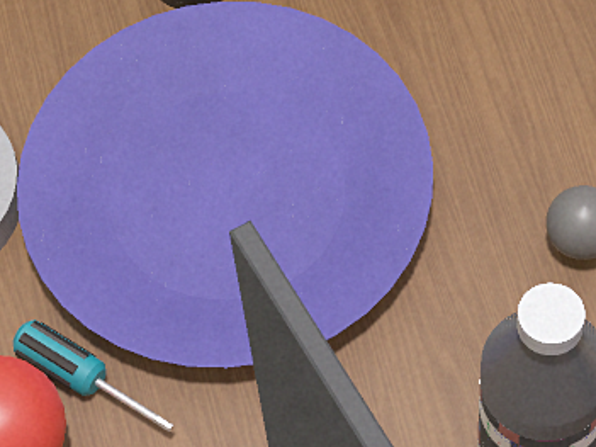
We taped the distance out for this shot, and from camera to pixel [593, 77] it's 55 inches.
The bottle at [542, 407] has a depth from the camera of 44.4 inches.
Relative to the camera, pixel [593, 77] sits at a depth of 55 inches.
